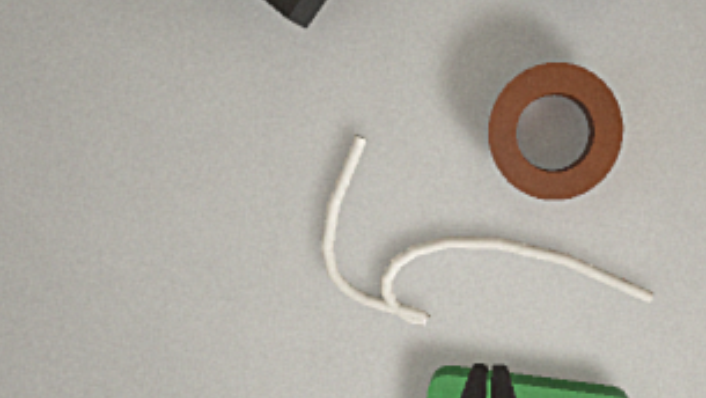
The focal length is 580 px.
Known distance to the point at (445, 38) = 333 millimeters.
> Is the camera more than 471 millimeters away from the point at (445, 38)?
no
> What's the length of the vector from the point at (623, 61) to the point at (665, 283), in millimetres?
132 millimeters
